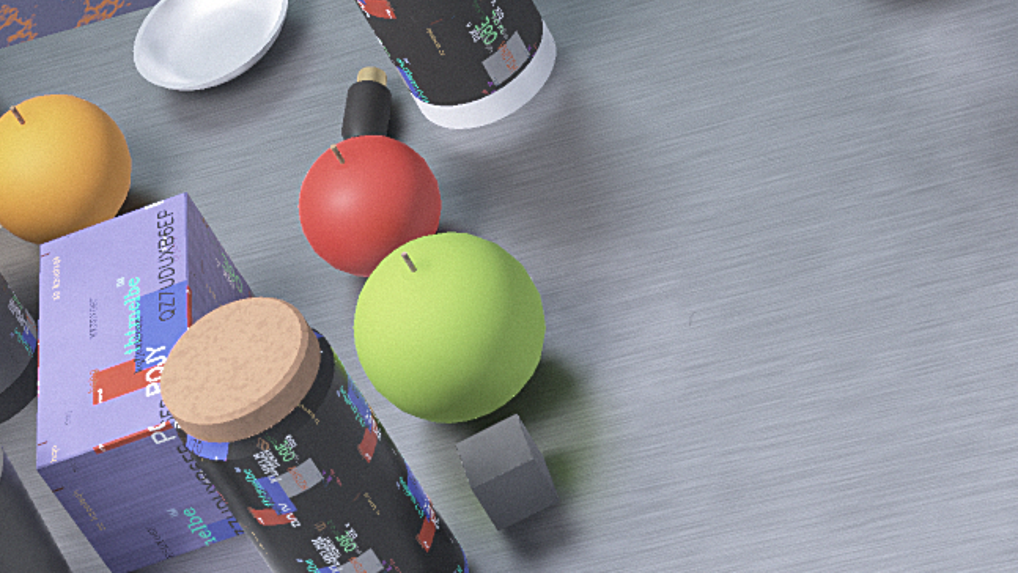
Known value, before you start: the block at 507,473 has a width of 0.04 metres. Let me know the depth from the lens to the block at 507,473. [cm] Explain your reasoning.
Real size = 4.0 cm (your figure)
Opposite edges: (472, 490), (542, 455)
Size in the image = sqrt((542 - 472)^2 + (490 - 455)^2) = 78 px
Focal length ≈ 4400 px
Distance = focal length * real size / size in the image = 4400 * 4.0 / 78 = 225.6 cm
